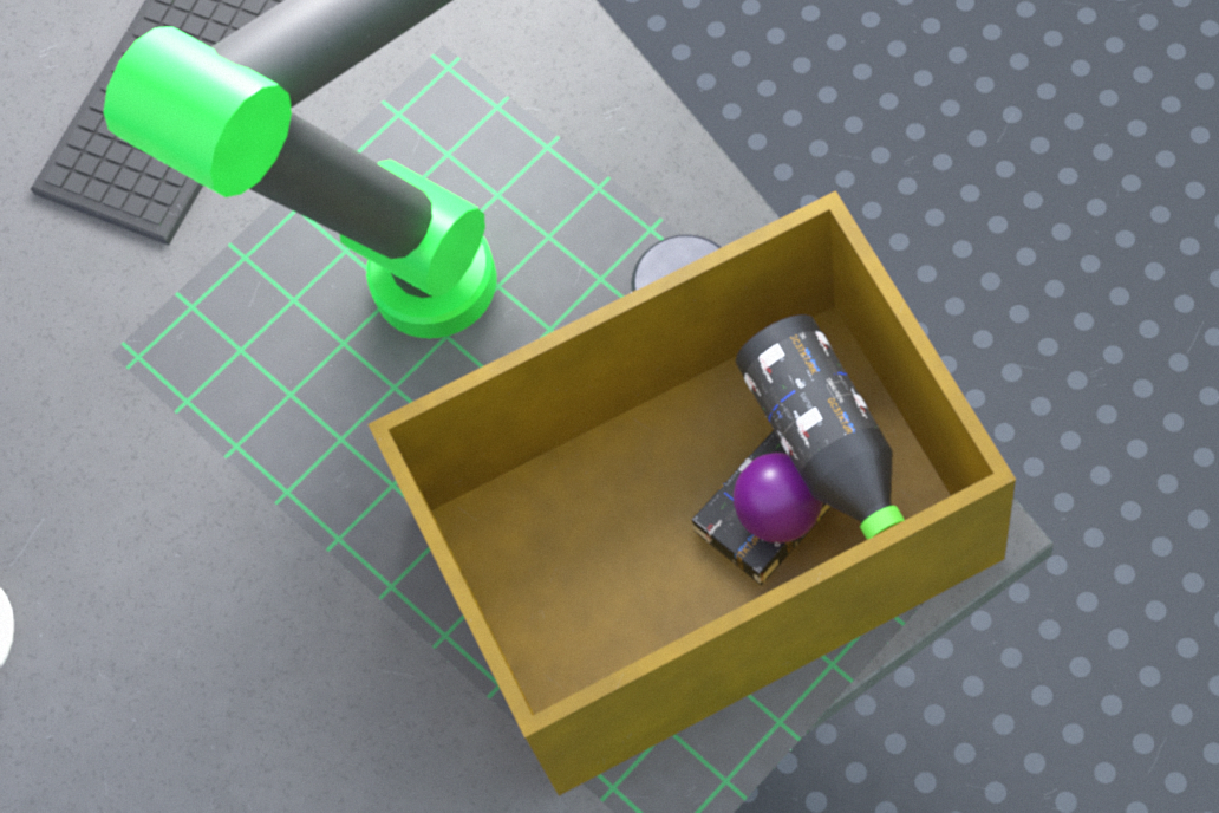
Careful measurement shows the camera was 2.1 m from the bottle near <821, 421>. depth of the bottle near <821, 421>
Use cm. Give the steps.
Depth = 210.0 cm, as given
There's nothing to calculate: the depth is 210.0 cm.
